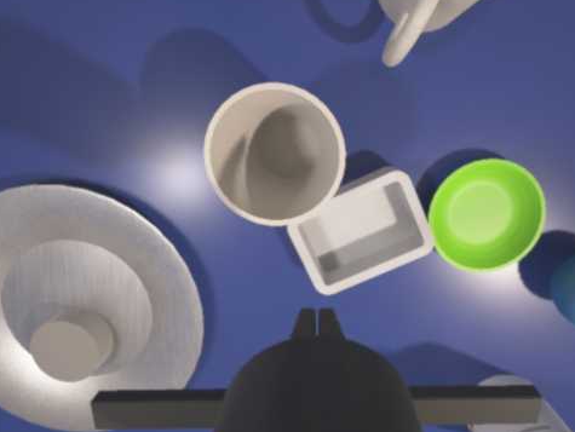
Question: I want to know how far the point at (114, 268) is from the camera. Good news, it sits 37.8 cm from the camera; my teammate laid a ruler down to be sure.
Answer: 37.8 cm

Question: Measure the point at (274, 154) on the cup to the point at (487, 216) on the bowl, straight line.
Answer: 20 cm

